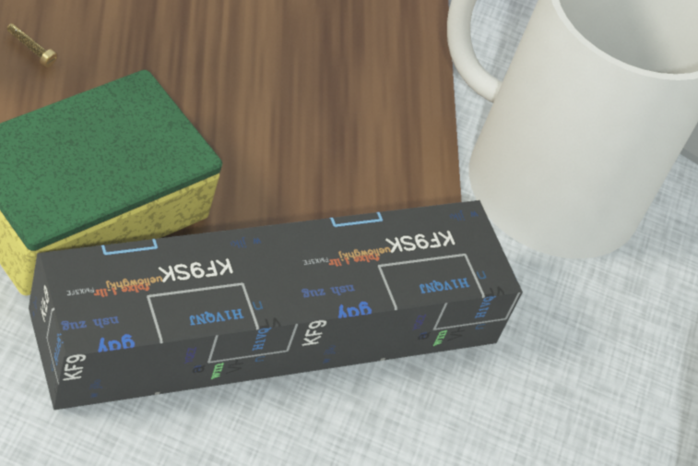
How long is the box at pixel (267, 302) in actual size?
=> 181mm.
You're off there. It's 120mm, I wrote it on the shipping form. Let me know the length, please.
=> 120mm.
